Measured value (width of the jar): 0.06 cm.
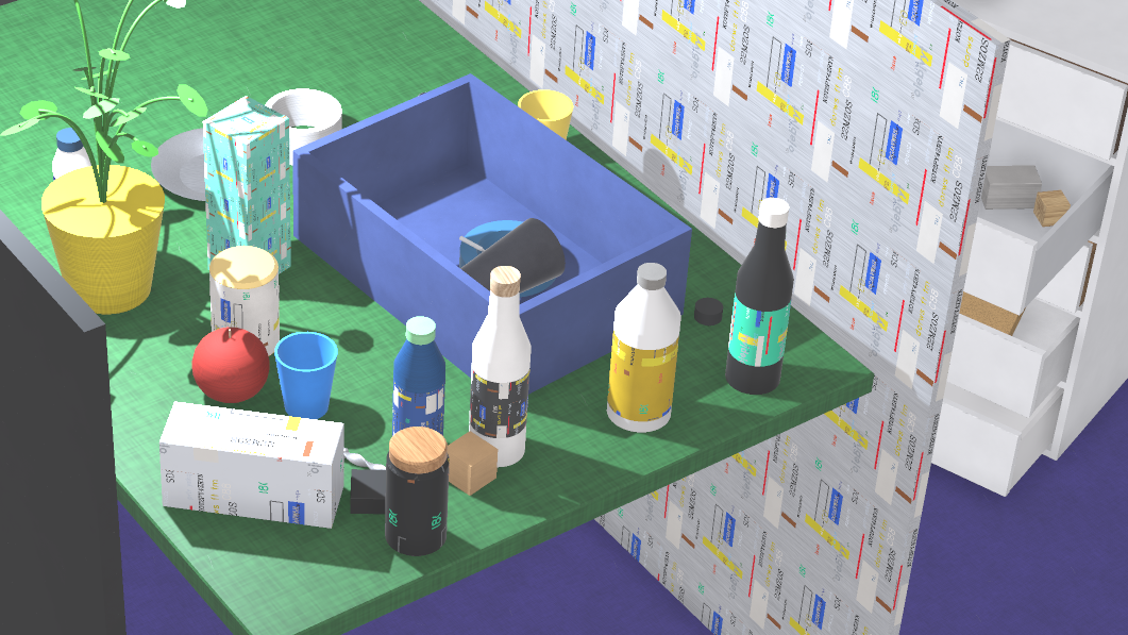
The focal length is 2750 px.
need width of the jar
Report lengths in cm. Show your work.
0.06 cm can't be right, so I'll go by the picture.
Depth: about 271.4 cm
Edges: (386, 490), (448, 492)
Apparent size = sqrt((448 - 386)^2 + (492 - 490)^2) = 62 px
Real size = depth * apparent size / focal length = 271.4 * 62 / 2750 = 6.1 cm
